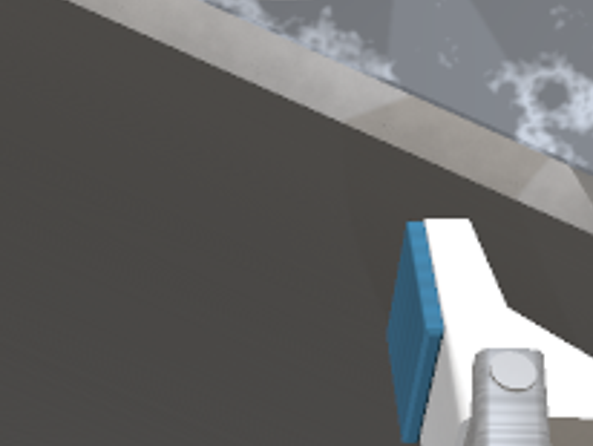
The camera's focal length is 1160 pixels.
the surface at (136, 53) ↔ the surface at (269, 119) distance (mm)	160
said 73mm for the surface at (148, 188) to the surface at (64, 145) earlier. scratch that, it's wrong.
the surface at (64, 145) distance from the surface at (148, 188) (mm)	78
